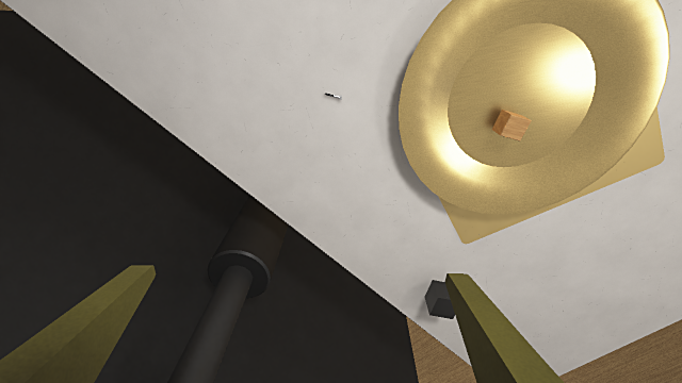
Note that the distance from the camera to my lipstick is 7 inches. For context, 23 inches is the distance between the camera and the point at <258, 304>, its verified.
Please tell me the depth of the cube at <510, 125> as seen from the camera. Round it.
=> roughly 13 inches
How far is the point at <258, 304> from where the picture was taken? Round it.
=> 23 inches
